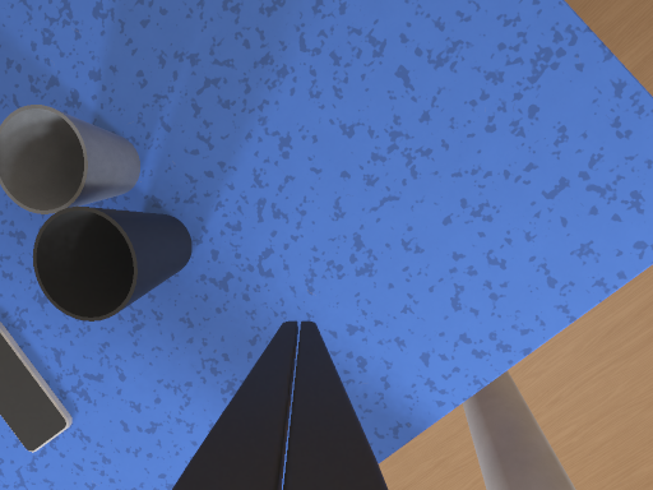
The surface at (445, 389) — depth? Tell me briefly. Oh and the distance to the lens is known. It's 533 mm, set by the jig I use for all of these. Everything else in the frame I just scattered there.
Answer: Measured from the camera, the surface at (445, 389) is 533 mm away.
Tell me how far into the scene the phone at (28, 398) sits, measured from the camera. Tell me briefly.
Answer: In camera coordinates, the phone at (28, 398) has a depth of 627 mm.
